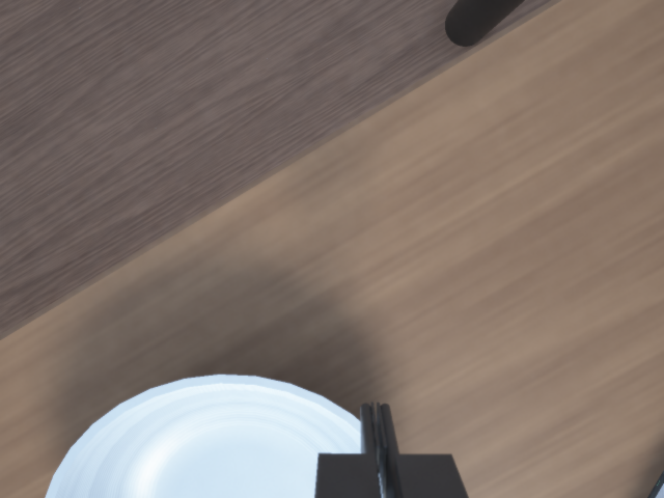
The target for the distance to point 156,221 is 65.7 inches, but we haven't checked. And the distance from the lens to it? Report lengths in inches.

Its depth is about 43.9 inches.

